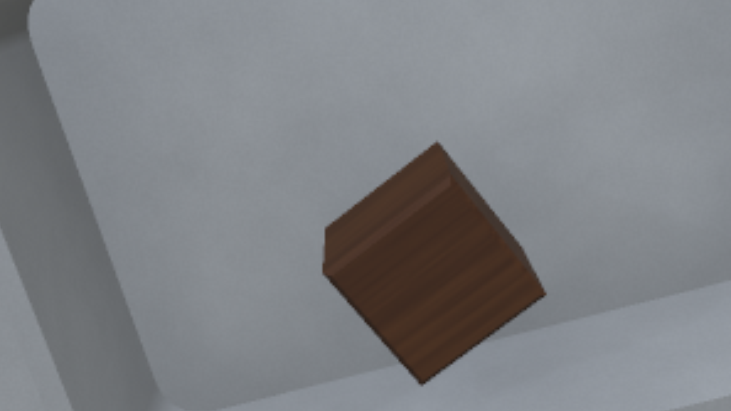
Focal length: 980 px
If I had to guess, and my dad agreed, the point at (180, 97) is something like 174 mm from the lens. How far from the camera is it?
232 mm
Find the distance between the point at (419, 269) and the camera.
208 mm
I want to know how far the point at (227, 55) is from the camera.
229 mm
